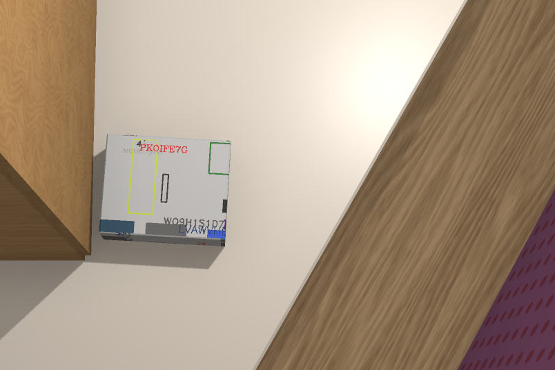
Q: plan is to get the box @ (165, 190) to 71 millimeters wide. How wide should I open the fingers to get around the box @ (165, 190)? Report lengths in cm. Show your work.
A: Distance ≈ 64.2 cm
Opposite edges: (103, 186), (227, 193)
Size in pixels = √((227 − 103)² + (193 − 186)²) = 124 px
Focal length ≈ 960 px
True size = distance × size in pixels ÷ focal length = 64.2 × 124 ÷ 960 = 8.3 cm
